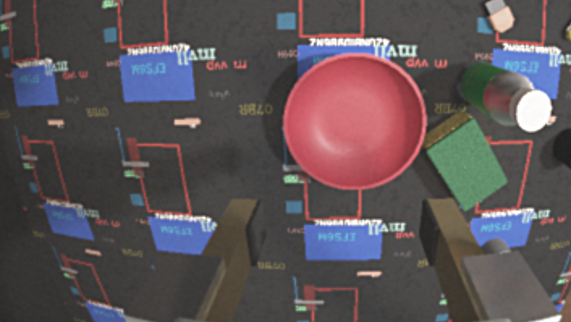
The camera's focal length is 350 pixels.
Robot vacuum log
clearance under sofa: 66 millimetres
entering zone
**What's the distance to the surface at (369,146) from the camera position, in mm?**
The camera sees the surface at (369,146) at a depth of 345 millimetres.

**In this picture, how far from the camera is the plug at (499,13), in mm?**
The plug at (499,13) sits 270 millimetres from the camera.

